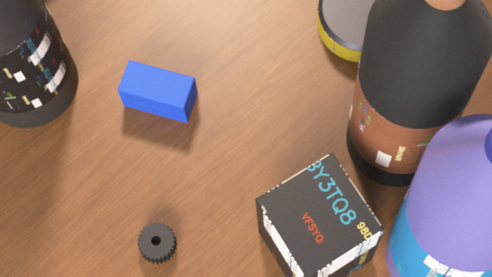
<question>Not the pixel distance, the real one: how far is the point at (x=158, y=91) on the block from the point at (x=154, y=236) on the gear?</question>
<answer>Around 12.5 cm.</answer>
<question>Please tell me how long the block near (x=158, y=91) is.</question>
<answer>Around 6.8 cm.</answer>
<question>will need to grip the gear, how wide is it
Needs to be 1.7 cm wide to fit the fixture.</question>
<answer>Around 3.2 cm.</answer>
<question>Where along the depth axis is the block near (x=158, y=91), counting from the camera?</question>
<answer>Around 84.3 cm.</answer>
